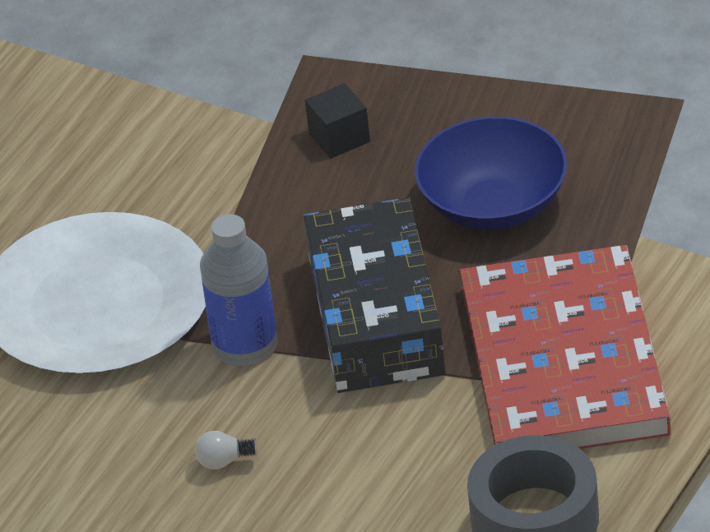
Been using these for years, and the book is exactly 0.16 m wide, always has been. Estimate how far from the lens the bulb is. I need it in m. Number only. 3.79
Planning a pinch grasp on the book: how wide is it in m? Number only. 0.16
